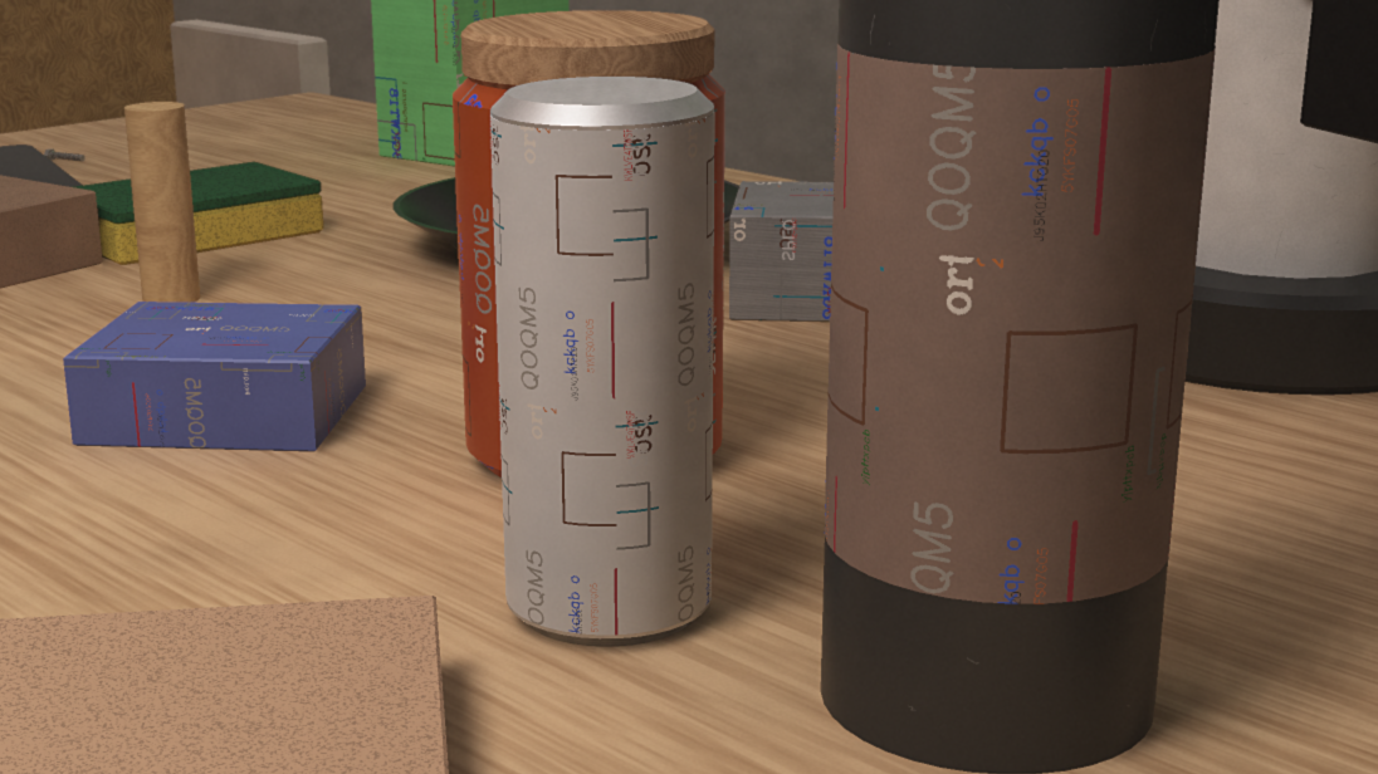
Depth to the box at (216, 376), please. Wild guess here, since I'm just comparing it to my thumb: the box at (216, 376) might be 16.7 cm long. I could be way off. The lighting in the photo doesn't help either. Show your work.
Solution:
Real size ~ 10.4 cm
Edge pixels: (64, 374), (364, 378)
Size in the image = sqrt((364 - 64)**2 + (378 - 374)**2) = 300 px
Focal length ~ 1910 px
Distance from the camera = focal length * real size / size in the image = 1910 * 10.4 / 300 = 66.2 cm
